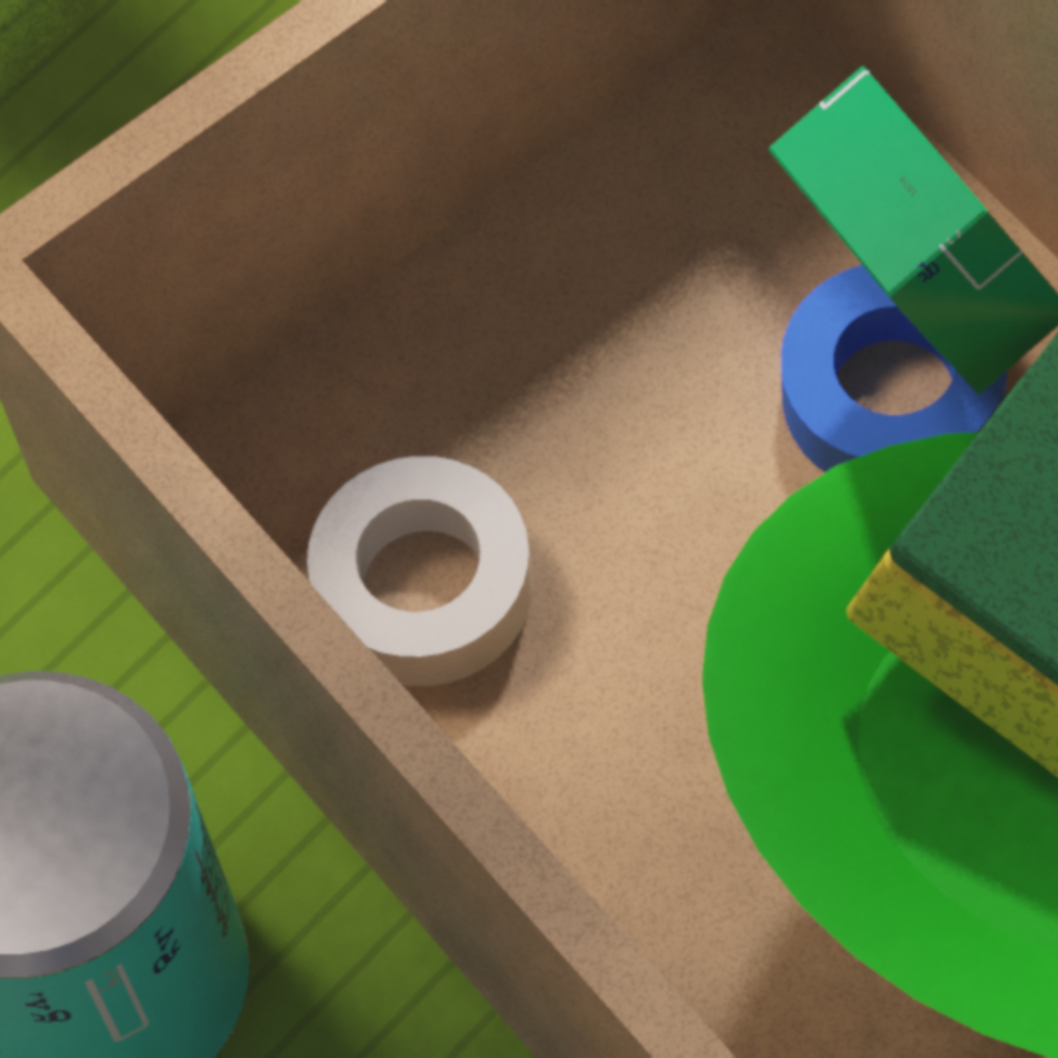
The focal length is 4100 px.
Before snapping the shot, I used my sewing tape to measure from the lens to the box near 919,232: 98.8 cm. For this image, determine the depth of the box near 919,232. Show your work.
Distance ~ 98.8 cm (your figure)
There's nothing to calculate: the depth is 98.8 cm.
